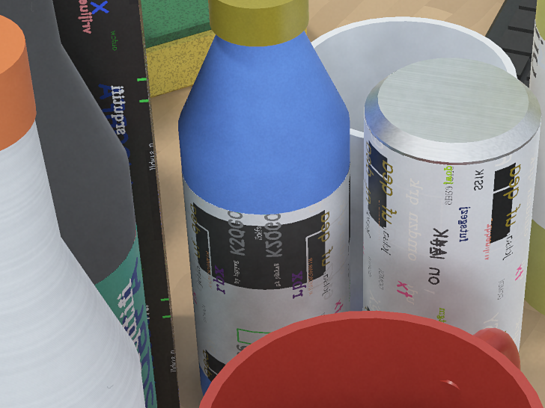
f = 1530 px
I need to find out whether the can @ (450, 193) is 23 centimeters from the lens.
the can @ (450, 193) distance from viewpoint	44.7 centimeters
